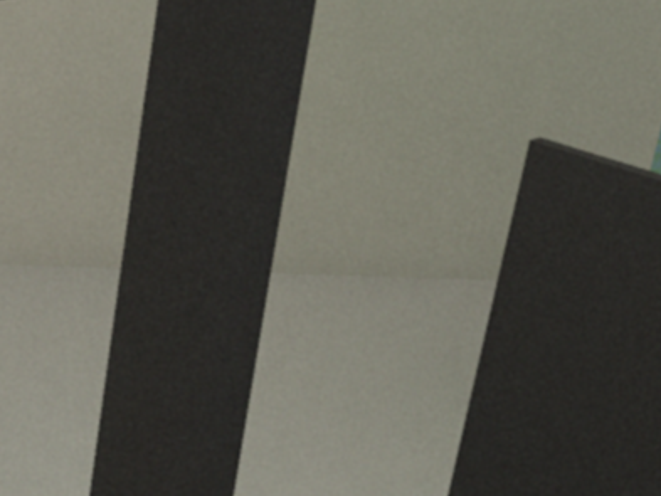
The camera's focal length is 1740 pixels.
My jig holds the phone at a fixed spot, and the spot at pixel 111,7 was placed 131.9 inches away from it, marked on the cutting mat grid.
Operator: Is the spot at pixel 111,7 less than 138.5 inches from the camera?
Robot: Yes
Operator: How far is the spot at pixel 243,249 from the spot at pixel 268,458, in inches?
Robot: I get 85 inches.
